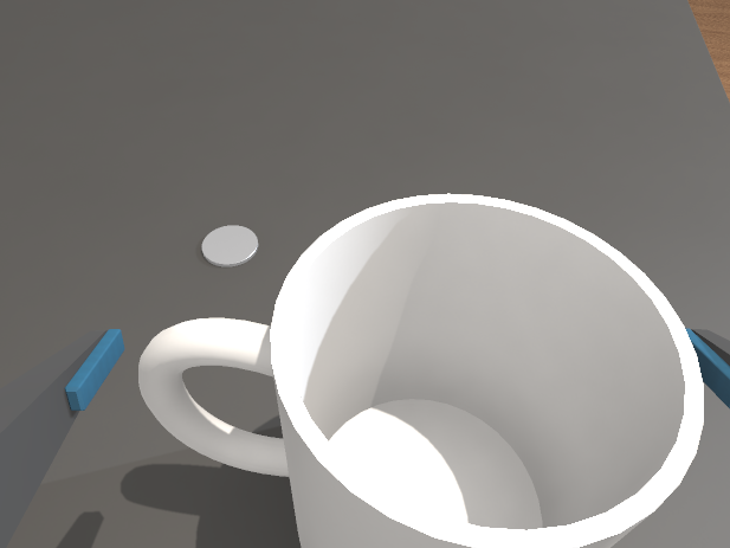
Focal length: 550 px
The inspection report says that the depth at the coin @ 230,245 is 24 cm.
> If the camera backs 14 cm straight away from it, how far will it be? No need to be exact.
38 cm
